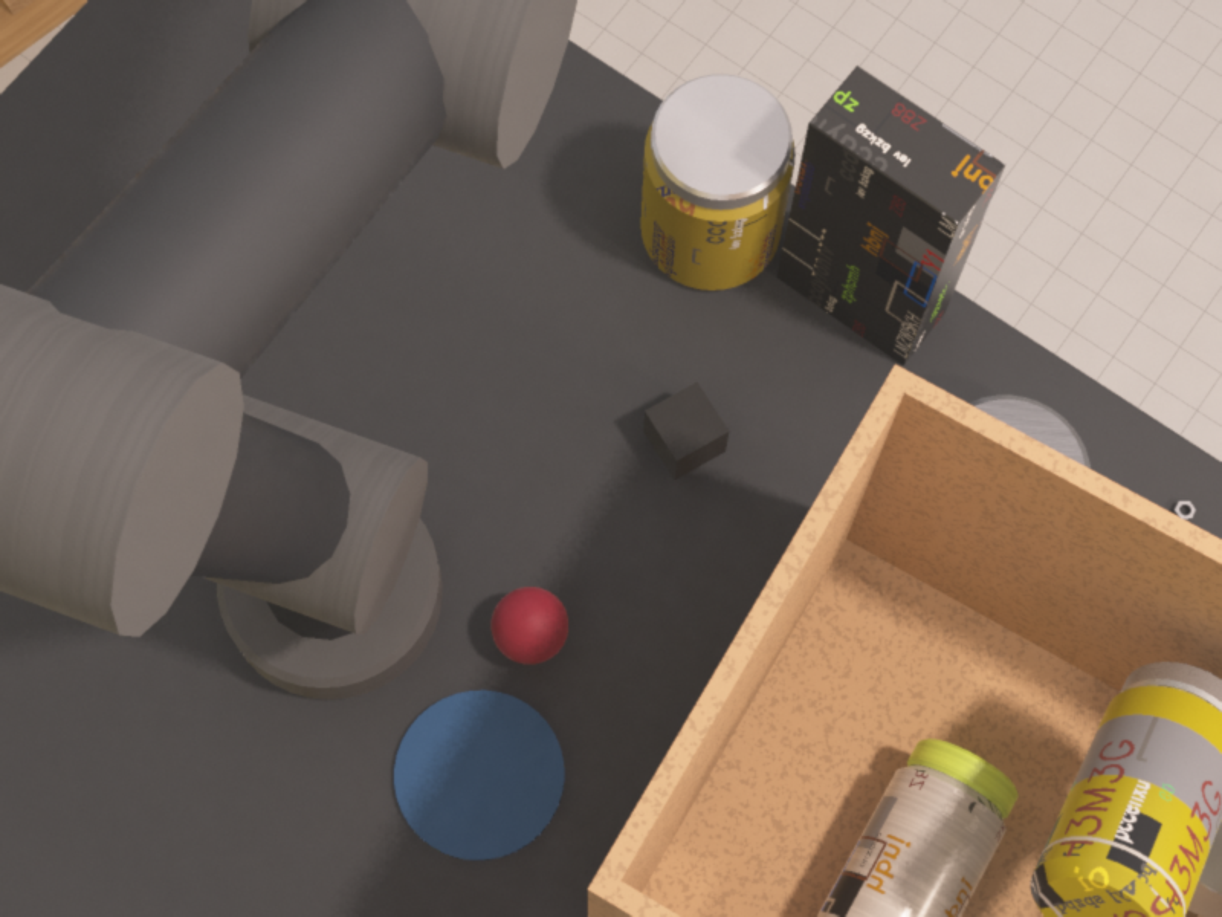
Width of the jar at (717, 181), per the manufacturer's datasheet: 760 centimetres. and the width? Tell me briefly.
Roughly 7.5 centimetres. The 760 centimetres figure must have the wrong number or unit.

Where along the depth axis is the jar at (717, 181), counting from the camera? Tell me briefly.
Depth: 103.1 centimetres.

